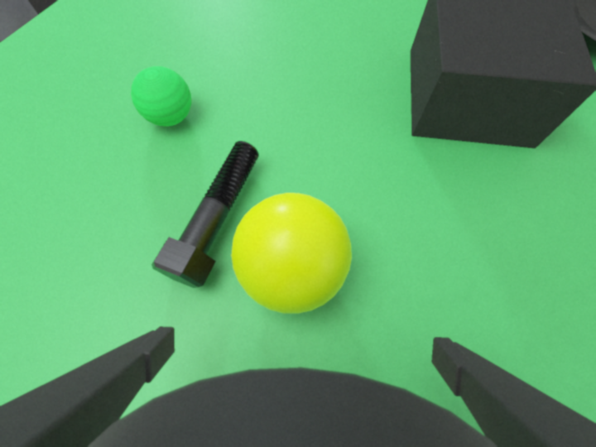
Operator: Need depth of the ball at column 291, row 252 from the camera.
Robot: 15.2 centimetres
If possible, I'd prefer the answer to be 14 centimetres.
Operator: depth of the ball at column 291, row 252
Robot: 15.2 centimetres
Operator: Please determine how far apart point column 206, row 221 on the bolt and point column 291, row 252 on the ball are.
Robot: 7.6 centimetres
